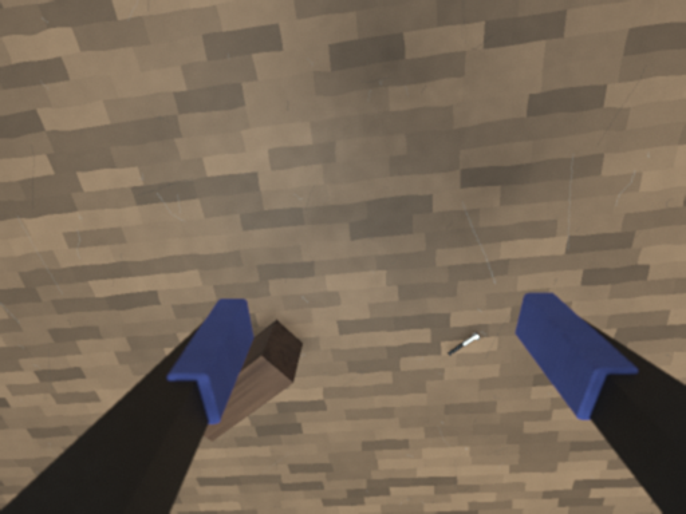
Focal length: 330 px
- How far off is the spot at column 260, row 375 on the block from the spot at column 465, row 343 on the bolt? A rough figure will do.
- 0.12 m
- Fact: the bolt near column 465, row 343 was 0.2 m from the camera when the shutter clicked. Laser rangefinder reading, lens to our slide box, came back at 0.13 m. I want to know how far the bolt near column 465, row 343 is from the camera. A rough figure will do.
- 0.2 m
